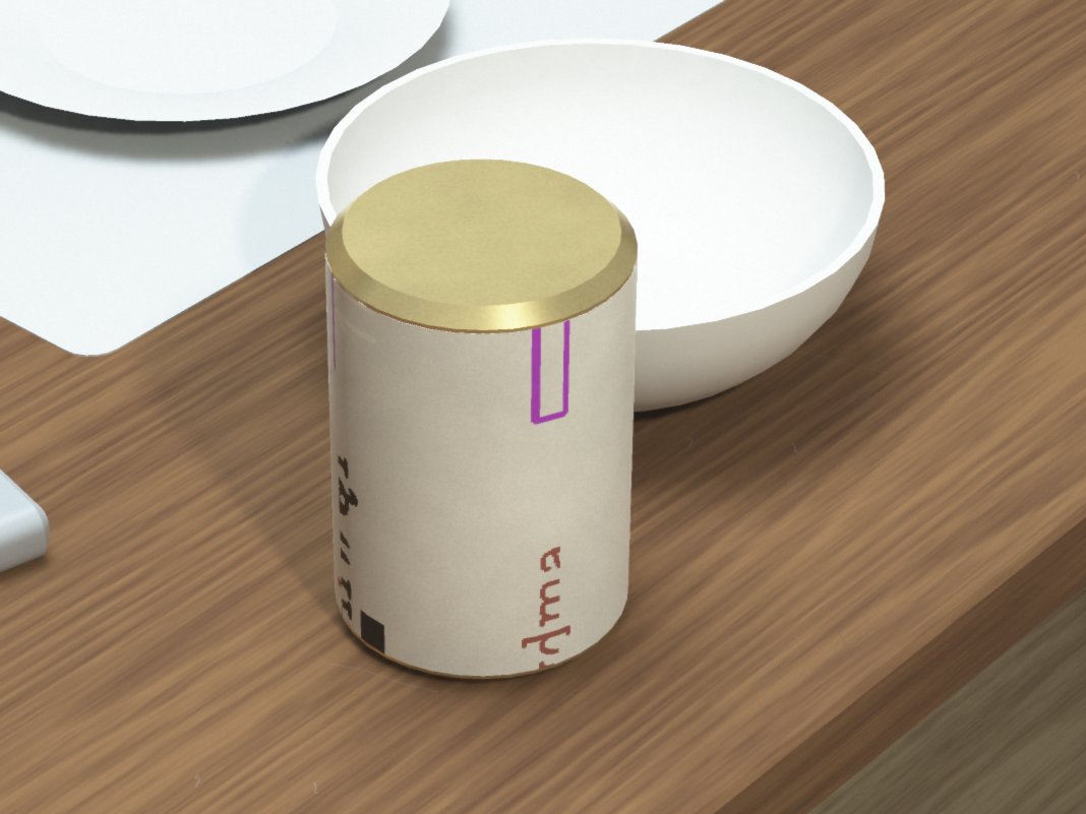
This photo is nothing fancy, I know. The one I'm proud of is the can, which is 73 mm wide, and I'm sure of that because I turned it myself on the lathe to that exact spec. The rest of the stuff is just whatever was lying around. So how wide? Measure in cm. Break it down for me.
Actual span ≈ 7.3 cm, as given
No estimate is needed, so the answer is 7.3 cm.
